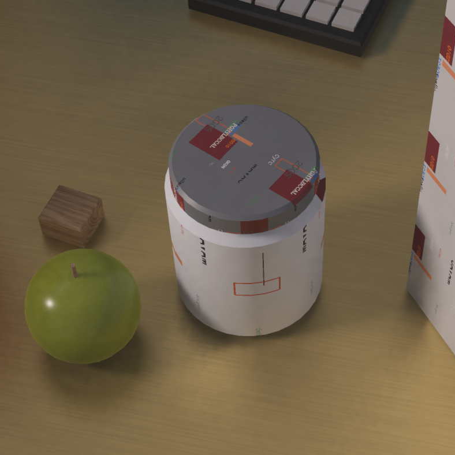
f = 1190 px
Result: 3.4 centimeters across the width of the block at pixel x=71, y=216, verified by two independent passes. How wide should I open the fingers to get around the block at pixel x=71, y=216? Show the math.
Physical size = 3.4 cm (from the question)
Answer: 3.4 cm
